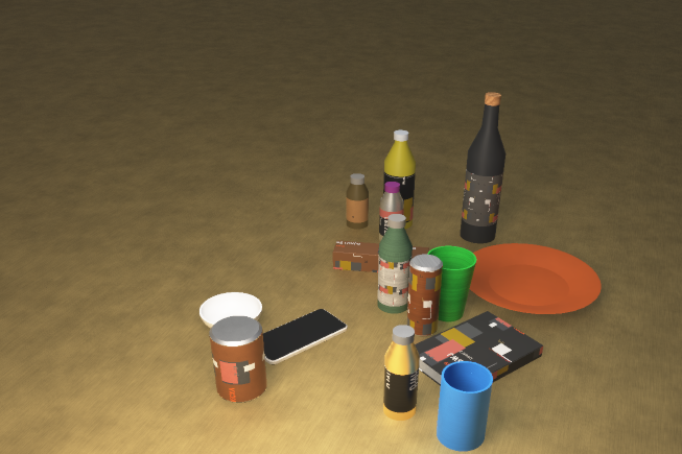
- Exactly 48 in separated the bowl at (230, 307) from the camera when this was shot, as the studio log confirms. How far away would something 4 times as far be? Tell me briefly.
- It works out to 192 in.
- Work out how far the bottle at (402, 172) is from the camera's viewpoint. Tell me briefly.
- 56.9 in from the camera.
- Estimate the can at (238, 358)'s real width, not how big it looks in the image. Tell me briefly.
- 2.8 in wide.
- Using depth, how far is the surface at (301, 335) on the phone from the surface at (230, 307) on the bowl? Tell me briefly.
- It comes to 5.9 in.
